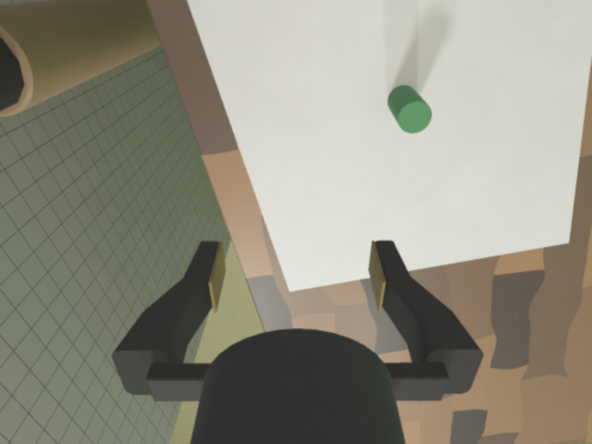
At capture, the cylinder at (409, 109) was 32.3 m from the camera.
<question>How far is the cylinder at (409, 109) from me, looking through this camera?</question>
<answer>I think there's been a mix-up: it looks like 32.3 cm, not 32.3 m.</answer>
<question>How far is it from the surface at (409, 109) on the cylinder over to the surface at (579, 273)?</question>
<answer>32.6 cm</answer>
